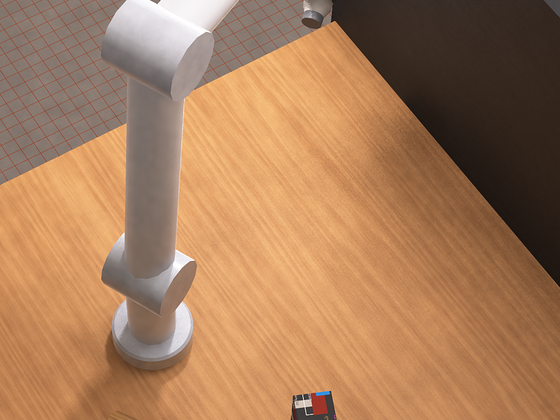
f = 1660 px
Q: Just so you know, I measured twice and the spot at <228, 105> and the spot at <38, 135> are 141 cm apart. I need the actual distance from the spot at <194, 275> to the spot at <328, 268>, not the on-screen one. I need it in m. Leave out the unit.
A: 0.37
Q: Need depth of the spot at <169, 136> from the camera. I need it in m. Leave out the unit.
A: 2.67
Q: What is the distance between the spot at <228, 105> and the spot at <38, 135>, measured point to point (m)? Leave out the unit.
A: 1.41
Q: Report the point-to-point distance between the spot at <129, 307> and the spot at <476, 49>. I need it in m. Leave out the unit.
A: 0.82
